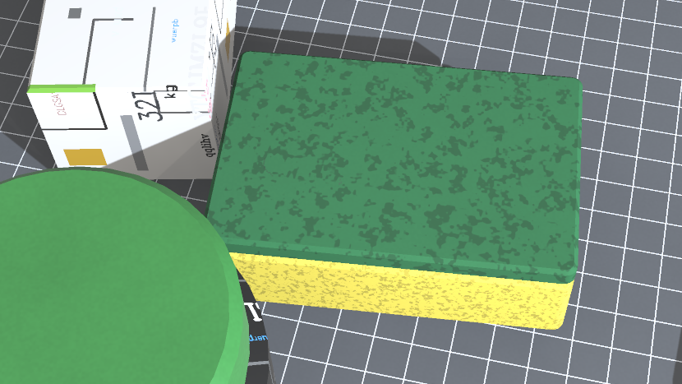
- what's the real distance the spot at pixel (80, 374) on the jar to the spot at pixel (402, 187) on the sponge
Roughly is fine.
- about 0.11 metres
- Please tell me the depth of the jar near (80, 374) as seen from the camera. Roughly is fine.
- about 0.19 metres
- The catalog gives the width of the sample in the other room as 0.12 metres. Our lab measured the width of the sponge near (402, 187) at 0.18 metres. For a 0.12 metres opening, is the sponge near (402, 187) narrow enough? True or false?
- false
